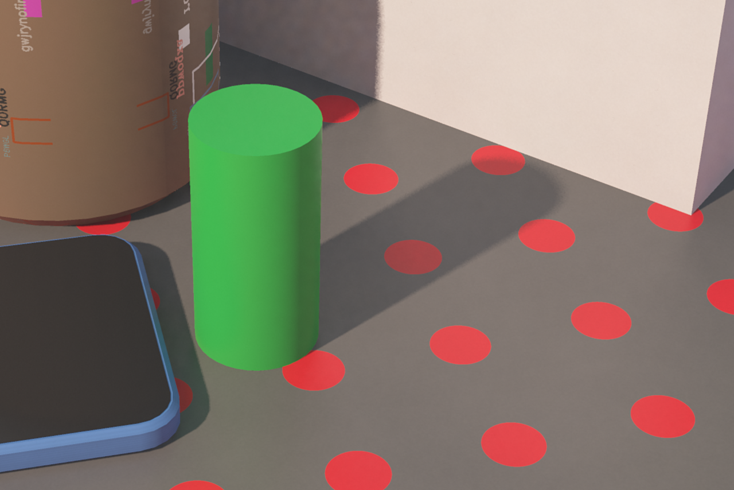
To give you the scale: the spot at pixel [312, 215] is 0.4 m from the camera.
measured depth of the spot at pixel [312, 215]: 0.4 m
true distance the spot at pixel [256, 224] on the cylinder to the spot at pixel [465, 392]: 0.06 m
